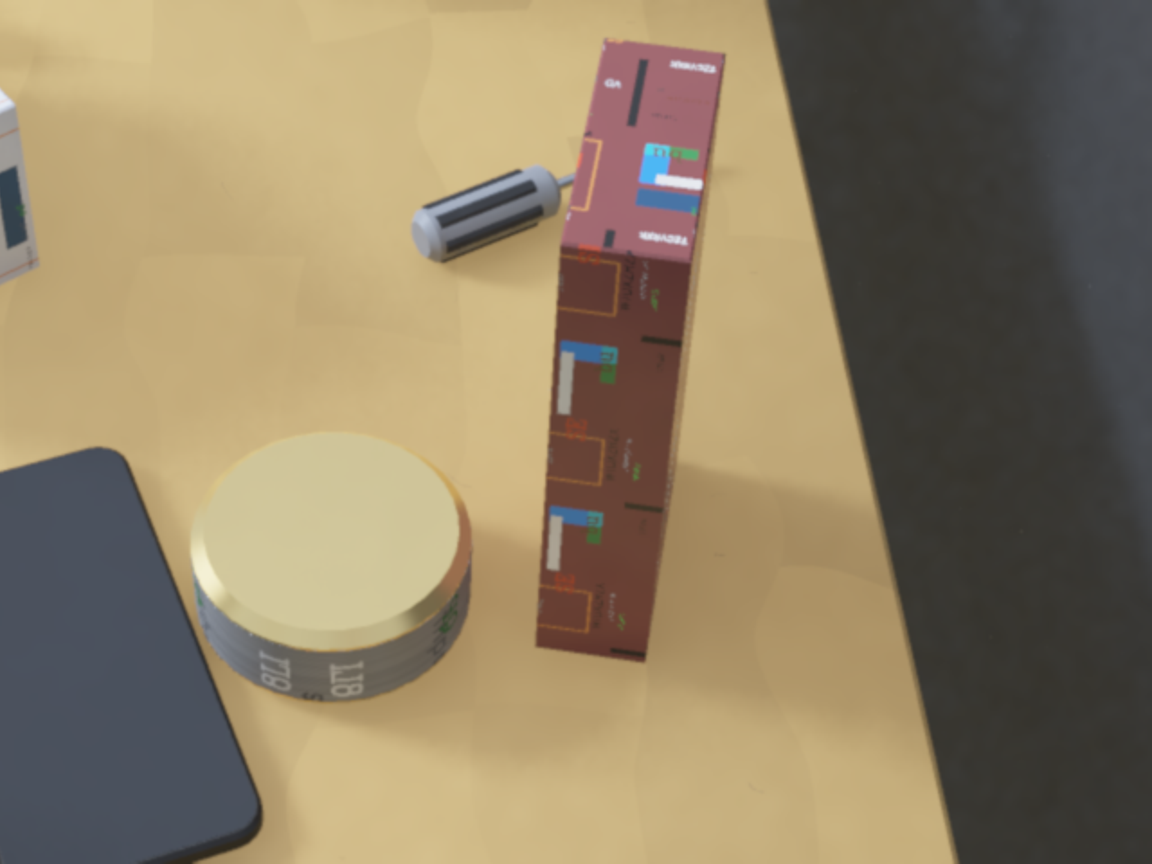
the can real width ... 8.3 cm.
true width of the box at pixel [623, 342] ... 3.6 cm.
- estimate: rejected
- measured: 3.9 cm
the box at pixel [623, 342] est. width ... 3.9 cm.
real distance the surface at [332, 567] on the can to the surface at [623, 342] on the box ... 14.5 cm.
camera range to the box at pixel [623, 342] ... 75 cm.
